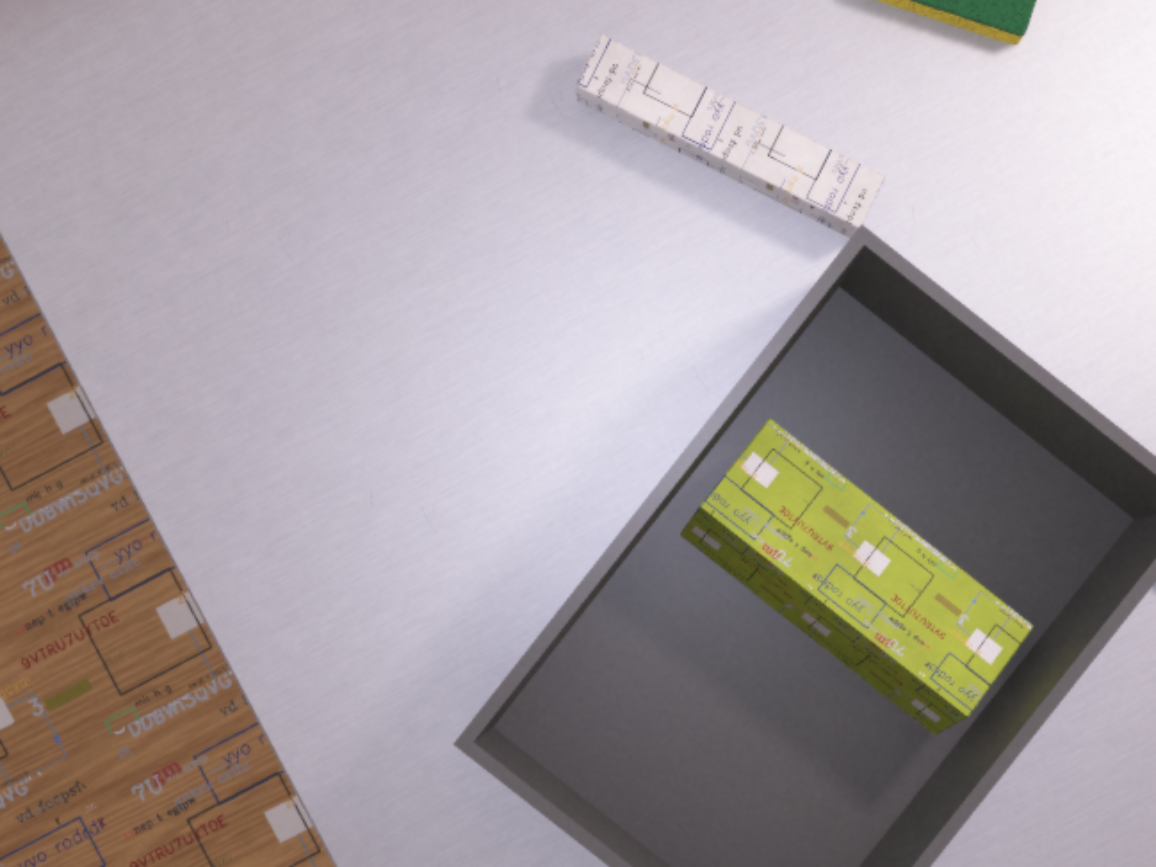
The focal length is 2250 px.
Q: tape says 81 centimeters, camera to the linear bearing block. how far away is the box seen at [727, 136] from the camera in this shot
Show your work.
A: True size ~ 19.9 cm
Opposite edges: (585, 66), (869, 207)
Apparent size = sqrt((869 - 585)**2 + (207 - 66)**2) = 317 px
Depth = focal length * true size / apparent size = 2250 * 19.9 / 317 = 141.2 cm
